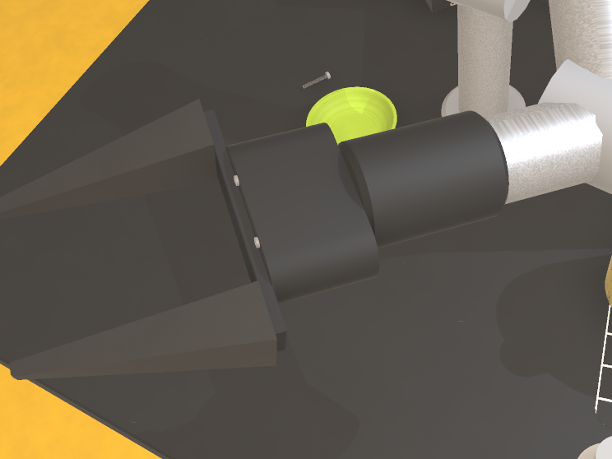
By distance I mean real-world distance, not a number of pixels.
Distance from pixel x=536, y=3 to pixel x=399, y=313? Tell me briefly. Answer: Between pixel x=399, y=313 and pixel x=536, y=3, the distance is 0.394 metres.
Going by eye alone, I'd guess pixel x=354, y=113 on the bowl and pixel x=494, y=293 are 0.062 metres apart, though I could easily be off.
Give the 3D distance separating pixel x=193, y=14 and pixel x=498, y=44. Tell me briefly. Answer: Between pixel x=193, y=14 and pixel x=498, y=44, the distance is 0.417 metres.
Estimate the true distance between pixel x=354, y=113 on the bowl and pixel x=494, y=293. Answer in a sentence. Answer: As the crow flies, pixel x=354, y=113 on the bowl to pixel x=494, y=293 is 0.242 metres.
